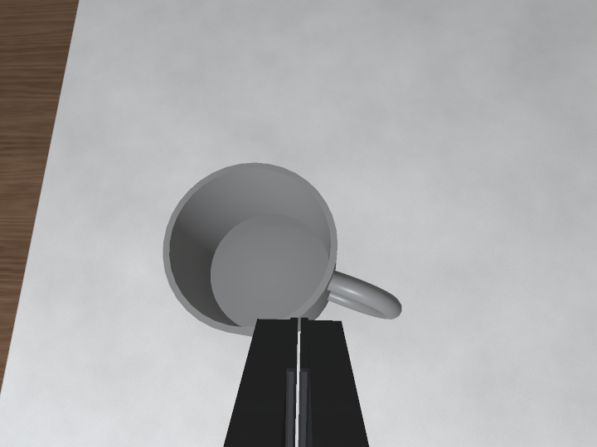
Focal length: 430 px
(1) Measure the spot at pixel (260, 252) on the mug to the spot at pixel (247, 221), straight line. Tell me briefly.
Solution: I'd say 2 cm.
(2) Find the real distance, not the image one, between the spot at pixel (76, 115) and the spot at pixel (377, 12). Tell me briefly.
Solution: Straight line: 23 cm.
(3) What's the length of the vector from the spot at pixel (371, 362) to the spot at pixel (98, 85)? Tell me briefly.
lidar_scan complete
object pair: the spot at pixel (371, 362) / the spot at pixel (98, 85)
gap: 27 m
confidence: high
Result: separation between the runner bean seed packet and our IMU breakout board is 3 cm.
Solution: That 27 m doesn't fit this picture. I'd estimate 27 cm.
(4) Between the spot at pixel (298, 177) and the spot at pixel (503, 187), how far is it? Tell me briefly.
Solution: Close to 15 cm.
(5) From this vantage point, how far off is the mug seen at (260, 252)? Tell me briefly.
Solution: That's 27 cm.
